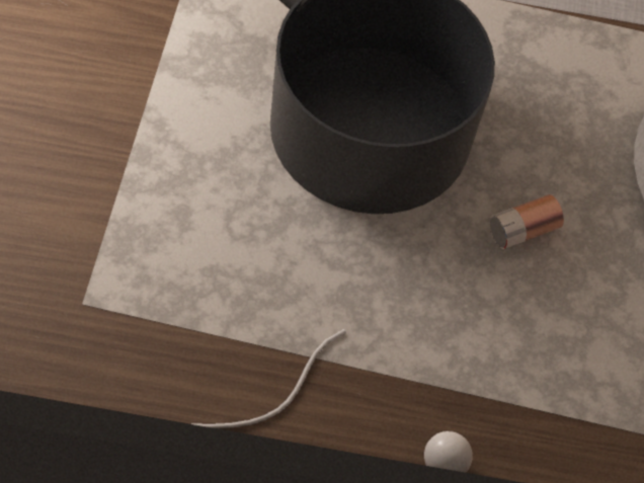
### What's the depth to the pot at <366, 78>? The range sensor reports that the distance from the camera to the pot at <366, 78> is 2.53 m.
2.53 m

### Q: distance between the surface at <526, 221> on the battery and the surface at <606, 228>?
0.12 m

